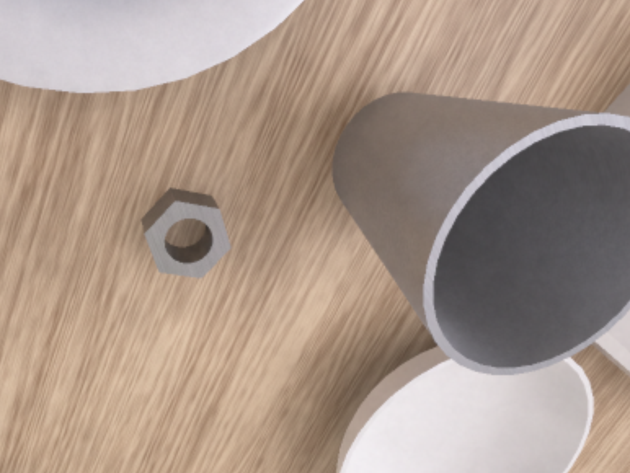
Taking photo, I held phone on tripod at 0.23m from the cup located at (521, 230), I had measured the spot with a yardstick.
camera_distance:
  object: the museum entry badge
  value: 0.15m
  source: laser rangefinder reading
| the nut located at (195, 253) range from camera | 0.24m |
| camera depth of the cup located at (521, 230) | 0.23m |
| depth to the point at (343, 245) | 0.27m |
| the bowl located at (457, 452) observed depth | 0.35m |
